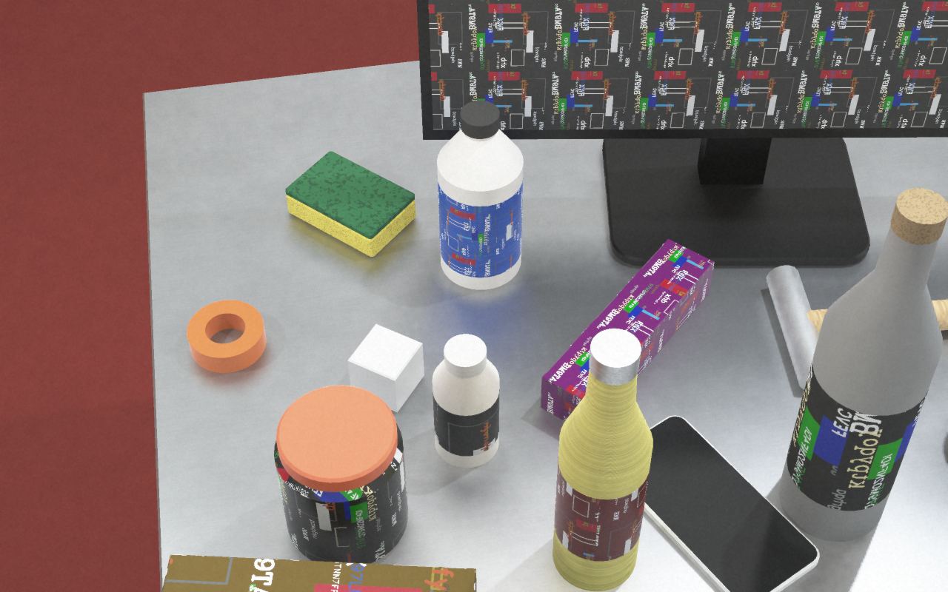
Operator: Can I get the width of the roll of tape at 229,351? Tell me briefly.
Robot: Just about 60 mm.
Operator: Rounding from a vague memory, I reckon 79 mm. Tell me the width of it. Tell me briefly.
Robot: 60 mm, roughly.
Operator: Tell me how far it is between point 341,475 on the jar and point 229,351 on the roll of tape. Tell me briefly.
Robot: Estimated: 228 mm.
